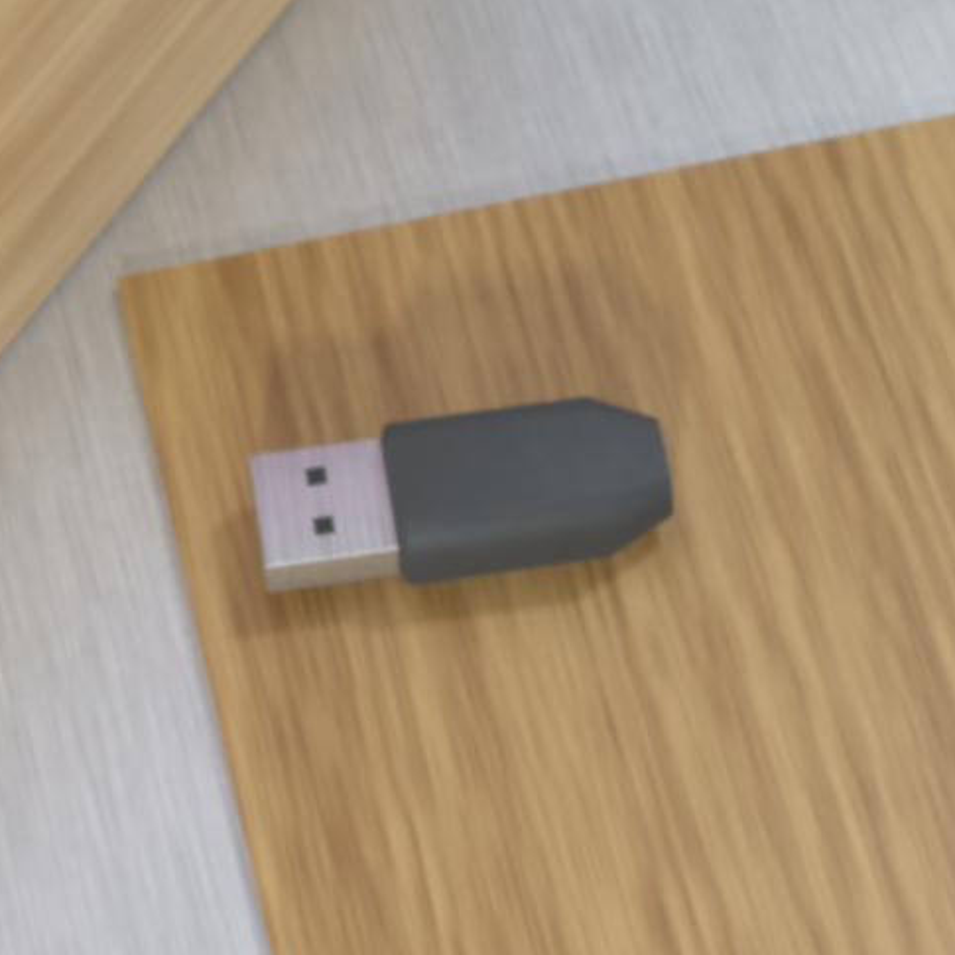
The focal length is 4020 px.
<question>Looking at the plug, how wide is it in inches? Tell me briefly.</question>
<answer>I'd estimate 0.6 in.</answer>
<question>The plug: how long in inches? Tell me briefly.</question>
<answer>Roughly 1.4 in.</answer>
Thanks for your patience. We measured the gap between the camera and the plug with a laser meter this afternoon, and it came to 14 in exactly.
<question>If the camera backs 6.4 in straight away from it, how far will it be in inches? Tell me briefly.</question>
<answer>Going by the figure you gave, it's 20.4 in.</answer>
